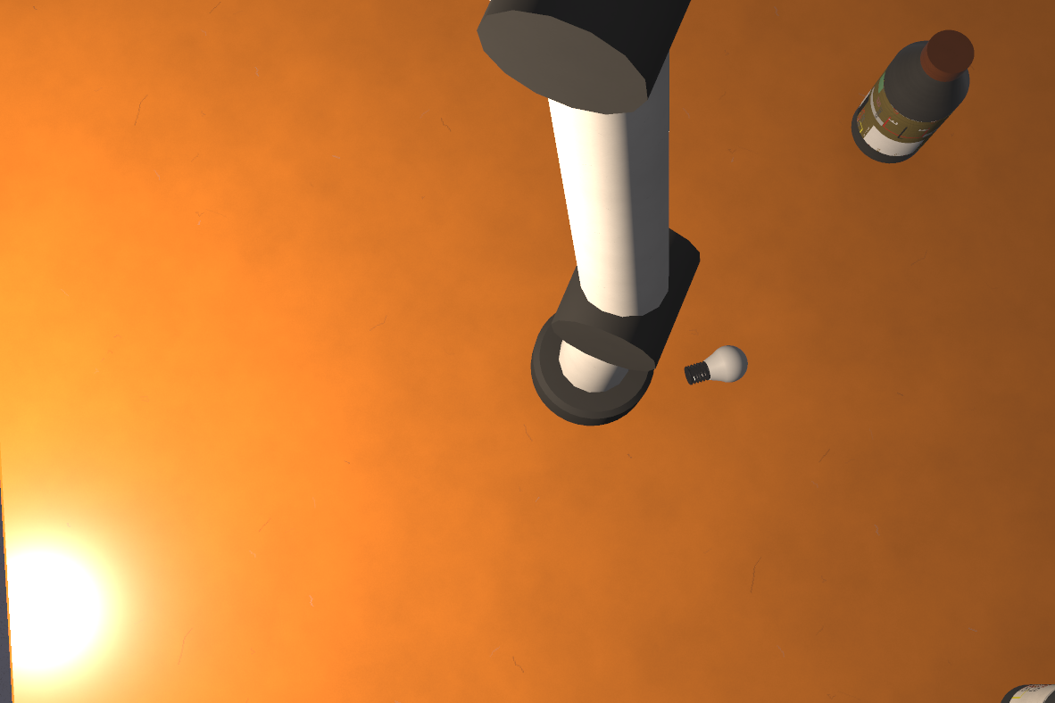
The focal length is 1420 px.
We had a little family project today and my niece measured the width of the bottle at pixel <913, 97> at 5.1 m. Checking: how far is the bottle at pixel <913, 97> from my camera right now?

93.3 centimetres.

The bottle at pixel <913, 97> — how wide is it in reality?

I think there's been a mix-up: it looks like 5.1 centimetres, not 5.1 m.

